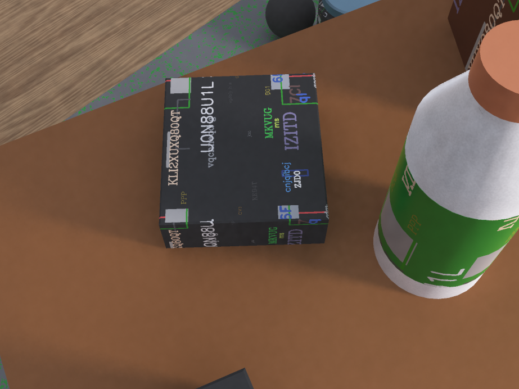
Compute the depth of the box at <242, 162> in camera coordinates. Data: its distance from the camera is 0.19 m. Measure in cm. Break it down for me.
Depth = 19.0 cm, as given
No estimate is needed, so the answer is 19.0 cm.
